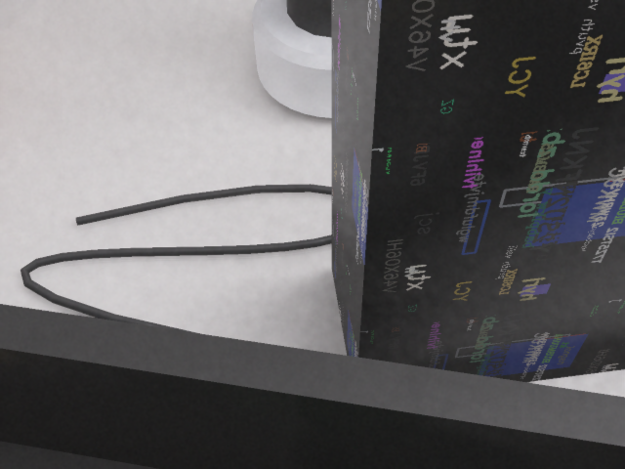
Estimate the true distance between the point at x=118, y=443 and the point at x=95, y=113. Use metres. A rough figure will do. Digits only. 0.17
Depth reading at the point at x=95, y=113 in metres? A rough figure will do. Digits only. 0.33
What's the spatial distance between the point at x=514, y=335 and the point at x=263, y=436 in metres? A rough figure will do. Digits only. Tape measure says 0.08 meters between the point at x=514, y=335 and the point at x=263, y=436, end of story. 0.08
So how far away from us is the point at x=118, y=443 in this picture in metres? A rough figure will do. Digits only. 0.21
